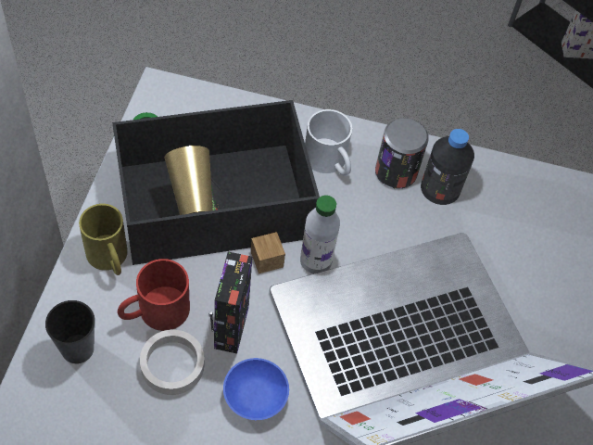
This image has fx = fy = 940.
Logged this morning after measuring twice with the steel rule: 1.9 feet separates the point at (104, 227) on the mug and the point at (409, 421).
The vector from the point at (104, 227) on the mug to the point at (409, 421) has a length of 1.9 feet.
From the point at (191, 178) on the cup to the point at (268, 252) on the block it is 0.6 feet.
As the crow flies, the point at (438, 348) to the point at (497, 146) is 4.9 feet.
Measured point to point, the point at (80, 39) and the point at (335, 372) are 6.2 feet apart.
